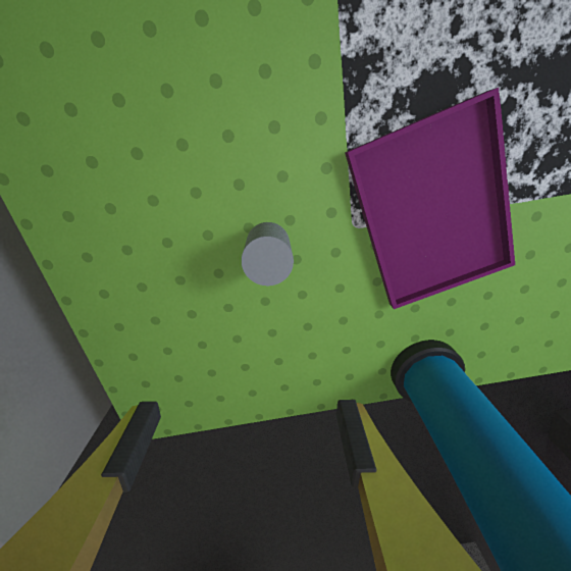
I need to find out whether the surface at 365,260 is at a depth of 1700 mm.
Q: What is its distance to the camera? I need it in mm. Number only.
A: 339
